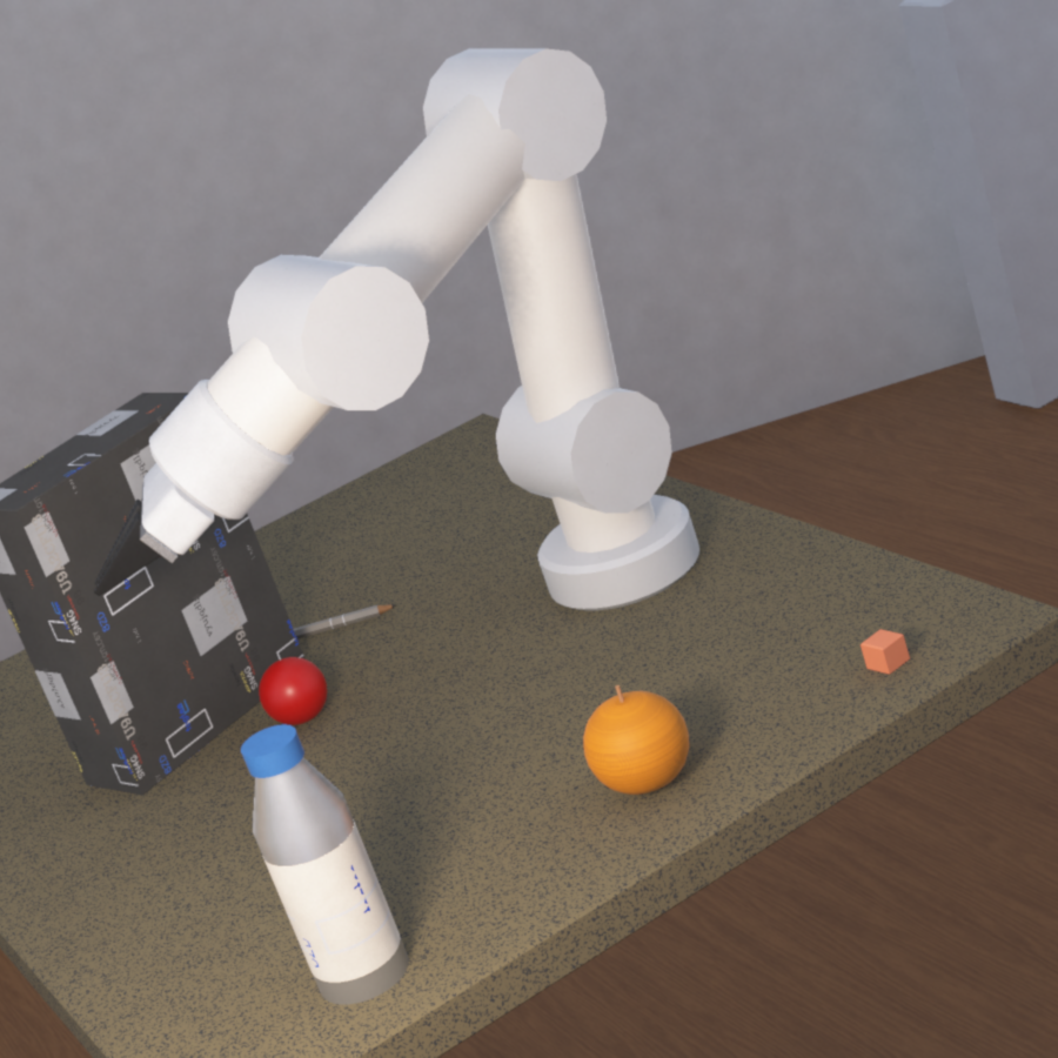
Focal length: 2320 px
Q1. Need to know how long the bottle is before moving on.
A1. 6.2 inches

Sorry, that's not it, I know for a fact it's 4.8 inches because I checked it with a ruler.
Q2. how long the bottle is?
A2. 4.8 inches

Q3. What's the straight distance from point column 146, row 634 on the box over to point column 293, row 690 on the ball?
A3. 3.2 inches

